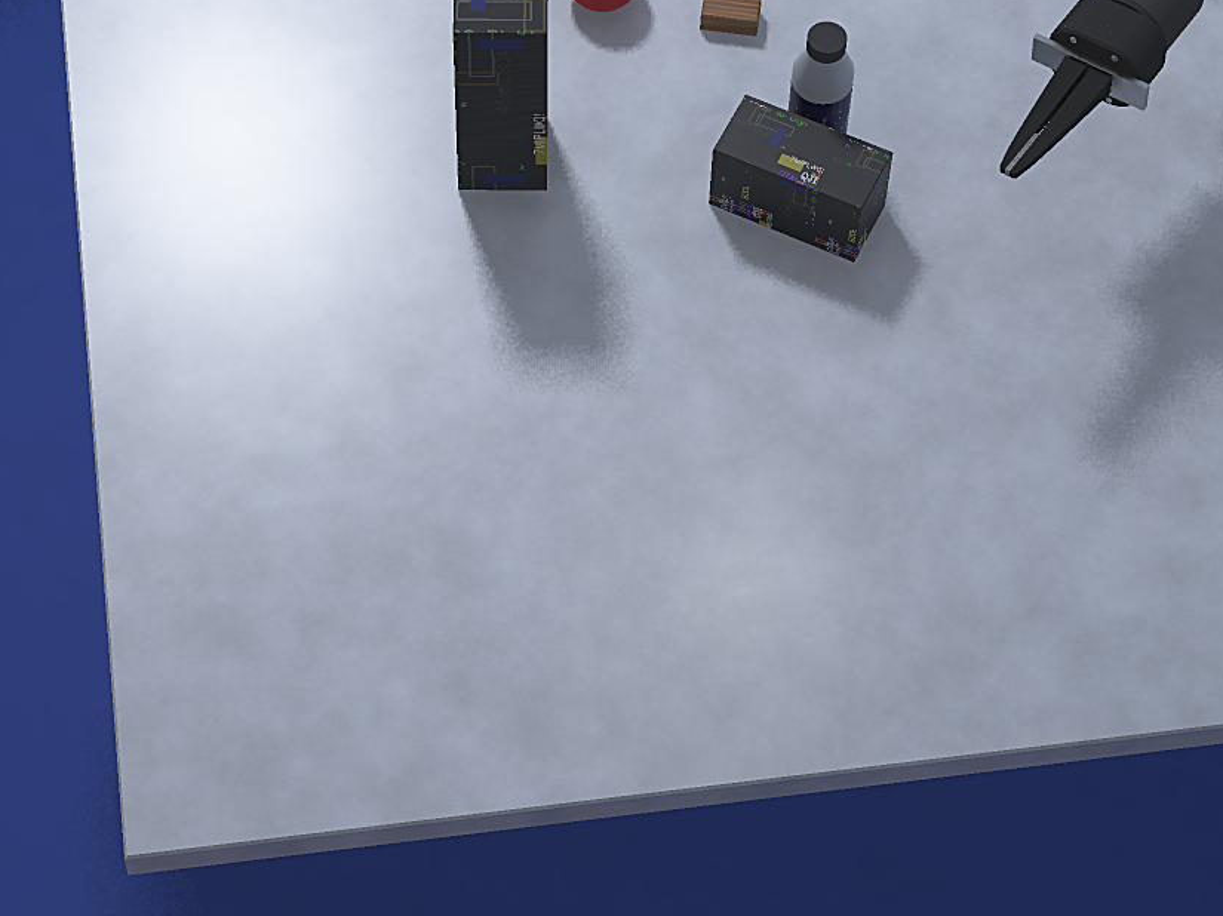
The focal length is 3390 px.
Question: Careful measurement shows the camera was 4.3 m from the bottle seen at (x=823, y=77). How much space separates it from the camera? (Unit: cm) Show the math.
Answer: Distance from the camera ≈ 430.0 cm (as stated)
There's nothing to calculate: the depth is 430.0 cm.
